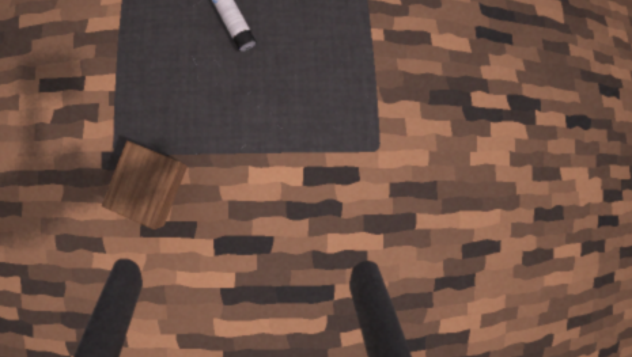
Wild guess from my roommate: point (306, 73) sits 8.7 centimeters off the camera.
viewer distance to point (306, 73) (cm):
37.1
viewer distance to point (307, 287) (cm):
36.3
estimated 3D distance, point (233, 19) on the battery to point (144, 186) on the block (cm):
17.3
